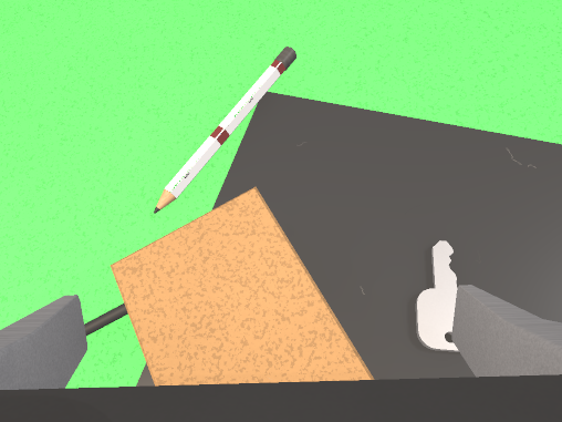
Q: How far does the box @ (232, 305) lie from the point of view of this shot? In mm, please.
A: 108
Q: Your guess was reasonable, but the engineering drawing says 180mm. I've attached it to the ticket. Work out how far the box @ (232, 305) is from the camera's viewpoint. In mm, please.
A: 180
